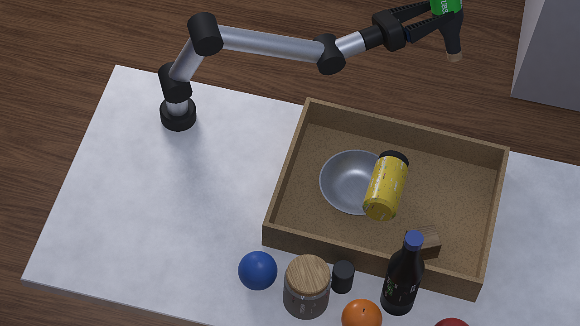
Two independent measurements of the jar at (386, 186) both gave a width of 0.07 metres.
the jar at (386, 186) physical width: 0.07 metres
